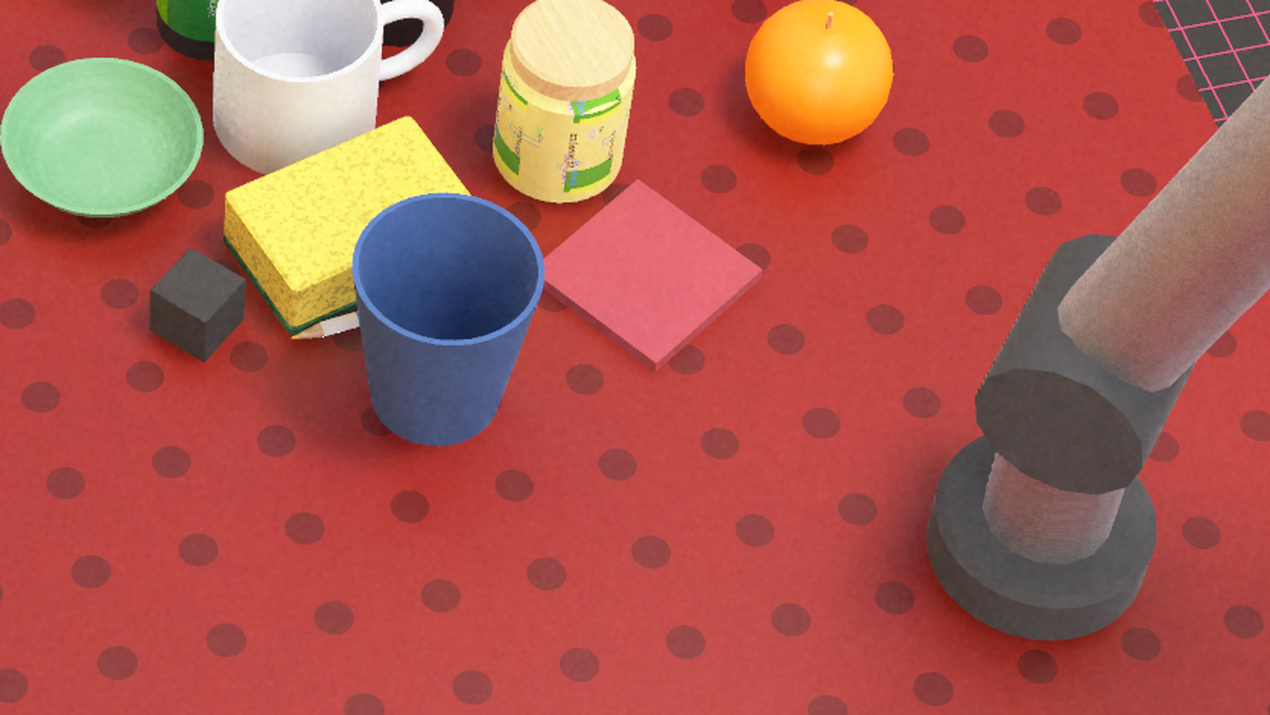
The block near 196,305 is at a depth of 205 cm.
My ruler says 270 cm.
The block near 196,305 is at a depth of 270 cm.
